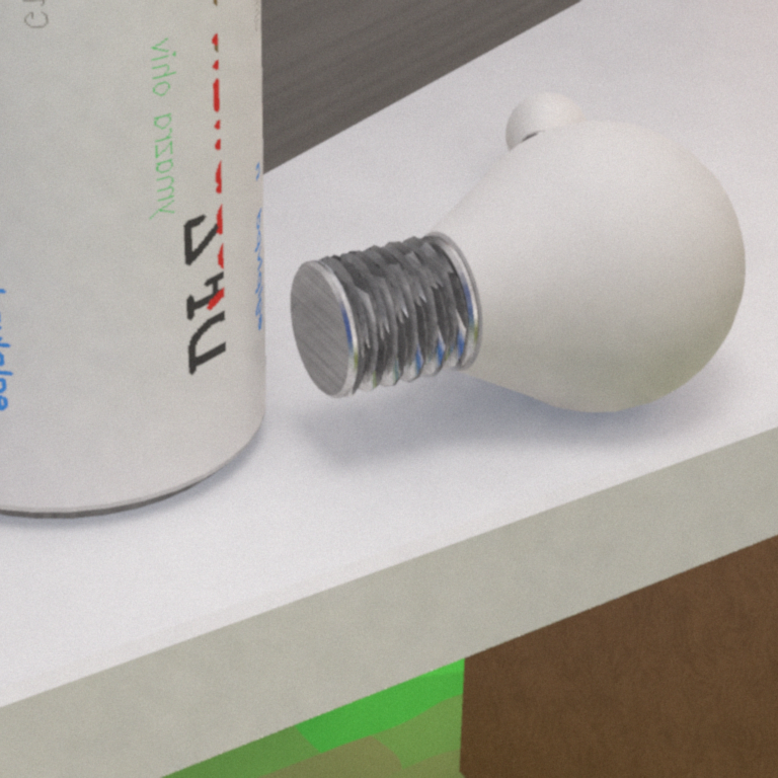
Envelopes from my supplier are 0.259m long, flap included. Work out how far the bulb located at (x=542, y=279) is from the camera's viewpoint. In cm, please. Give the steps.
Real size ≈ 7.2 cm
Endpoints: (382, 385), (726, 195)
Apparent size = √((726 - 382)² + (385 - 195)²) = 393 px
Focal length ≈ 1960 px
Depth = focal length × real size / apparent size = 1960 × 7.2 / 393 = 35.9 cm
